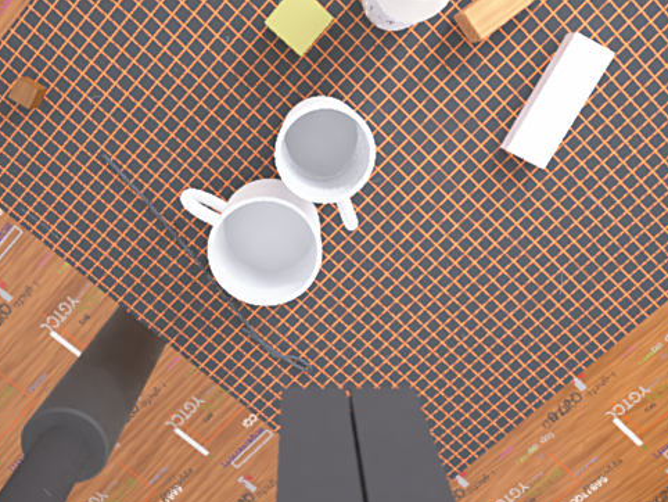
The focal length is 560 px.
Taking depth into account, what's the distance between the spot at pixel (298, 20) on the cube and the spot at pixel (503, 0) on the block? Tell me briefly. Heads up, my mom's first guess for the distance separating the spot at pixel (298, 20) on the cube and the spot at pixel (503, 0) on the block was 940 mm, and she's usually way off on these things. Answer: Estimated: 162 mm.
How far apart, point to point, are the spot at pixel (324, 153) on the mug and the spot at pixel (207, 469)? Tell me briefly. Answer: Close to 1136 mm.
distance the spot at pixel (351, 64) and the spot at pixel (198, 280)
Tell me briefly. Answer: Estimated: 245 mm.
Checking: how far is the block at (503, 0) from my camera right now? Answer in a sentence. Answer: The depth is 437 mm.
